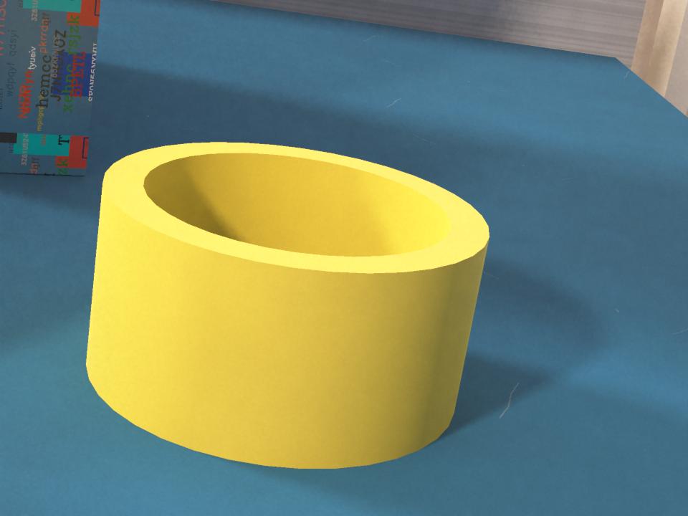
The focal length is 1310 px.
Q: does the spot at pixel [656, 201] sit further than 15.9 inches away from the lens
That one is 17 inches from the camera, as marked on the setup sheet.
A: Yes.
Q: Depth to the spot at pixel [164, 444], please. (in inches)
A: 9.1
